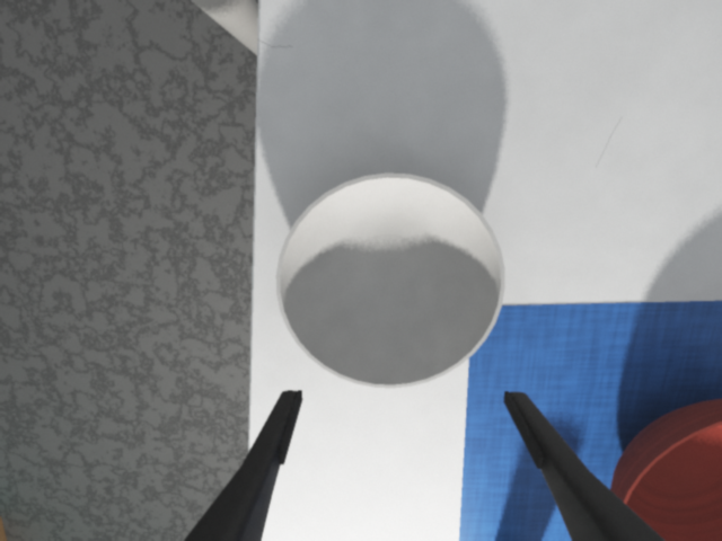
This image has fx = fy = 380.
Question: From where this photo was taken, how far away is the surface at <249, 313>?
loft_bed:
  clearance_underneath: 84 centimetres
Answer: 134.4 centimetres

